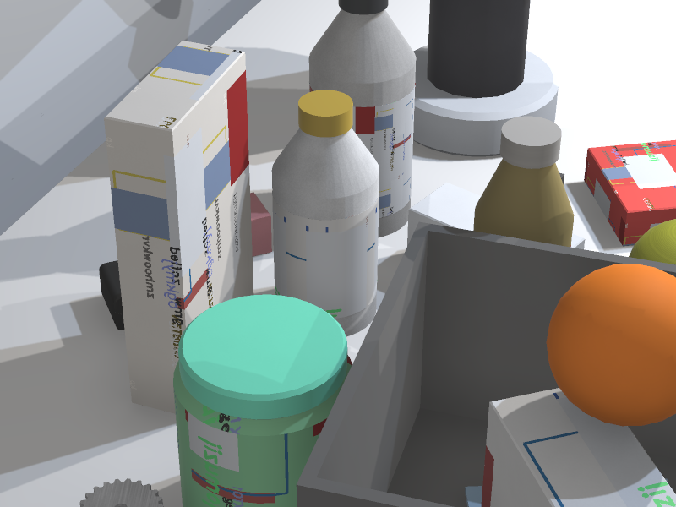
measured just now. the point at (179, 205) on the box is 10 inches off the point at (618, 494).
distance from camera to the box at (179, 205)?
29.2 inches
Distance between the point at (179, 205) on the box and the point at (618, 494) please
10 inches
